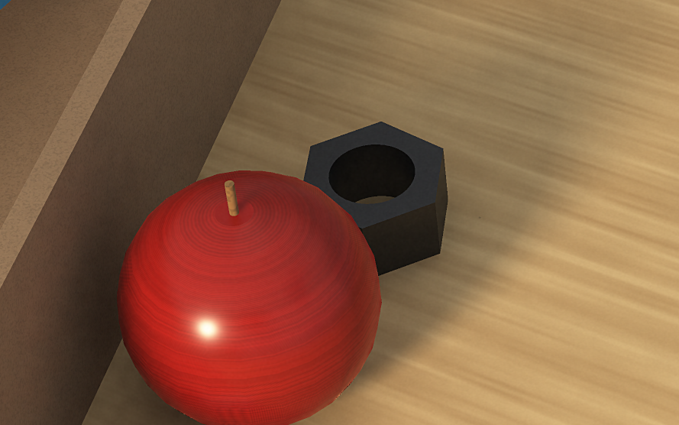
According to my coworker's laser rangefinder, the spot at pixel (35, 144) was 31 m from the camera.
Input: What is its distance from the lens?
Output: 31 m can't be right. It looks like about 31 inches.
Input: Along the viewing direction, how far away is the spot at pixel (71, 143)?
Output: 27 inches
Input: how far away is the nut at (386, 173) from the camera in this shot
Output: 30 inches
